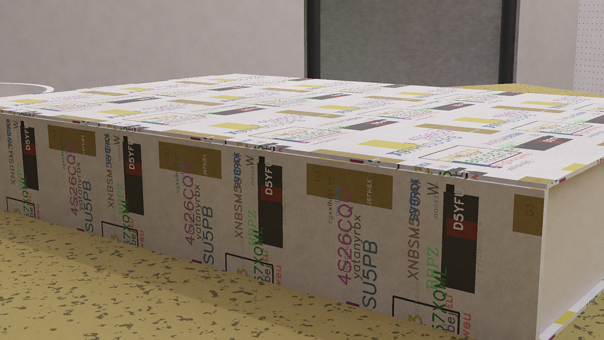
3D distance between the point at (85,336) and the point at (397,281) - 6.7 cm
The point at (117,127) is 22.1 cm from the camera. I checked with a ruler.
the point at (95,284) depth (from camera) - 19.2 cm
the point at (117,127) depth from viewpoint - 22.1 cm
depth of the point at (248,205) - 19.3 cm
